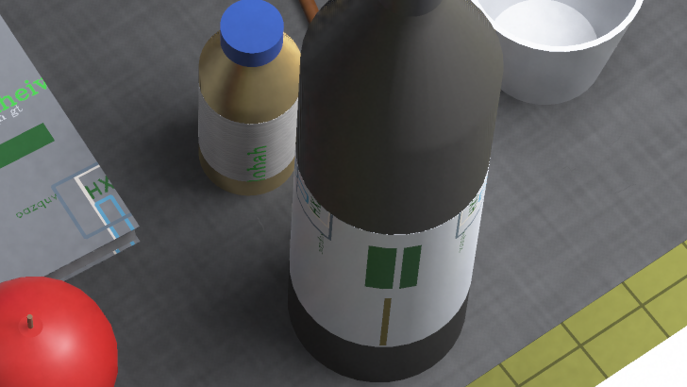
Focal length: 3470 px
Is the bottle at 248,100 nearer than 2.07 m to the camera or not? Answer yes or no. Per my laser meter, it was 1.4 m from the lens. yes
